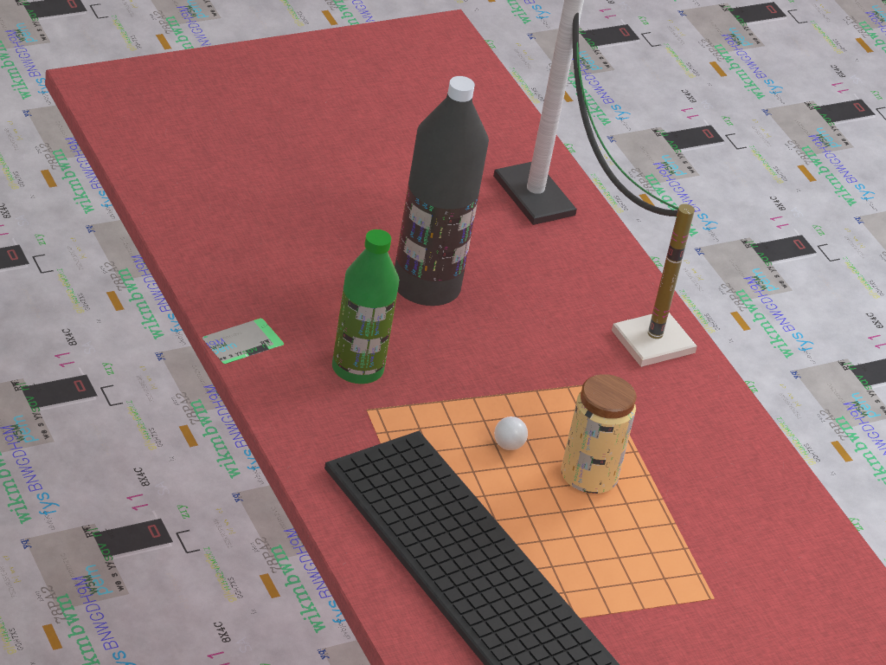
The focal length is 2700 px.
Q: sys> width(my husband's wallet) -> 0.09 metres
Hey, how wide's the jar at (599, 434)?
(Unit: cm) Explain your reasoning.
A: Distance from the camera: about 311.2 cm
Edges: (571, 427), (628, 441)
Size in the image = sqrt((628 - 571)^2 + (441 - 427)^2) = 59 px
Real size = distance from the camera * size in the image / focal length = 311.2 * 59 / 2700 = 6.8 cm
